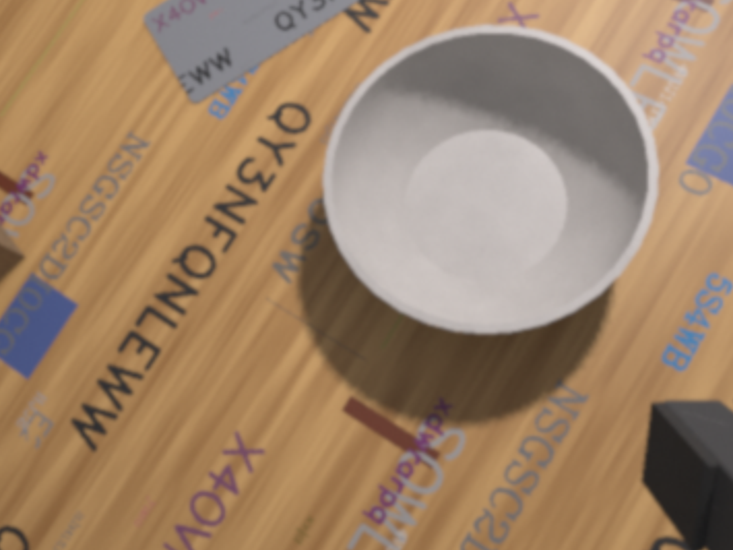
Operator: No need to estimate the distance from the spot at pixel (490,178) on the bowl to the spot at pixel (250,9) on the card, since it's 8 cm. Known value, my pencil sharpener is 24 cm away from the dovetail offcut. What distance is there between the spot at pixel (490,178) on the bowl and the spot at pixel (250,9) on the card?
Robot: 8 cm.
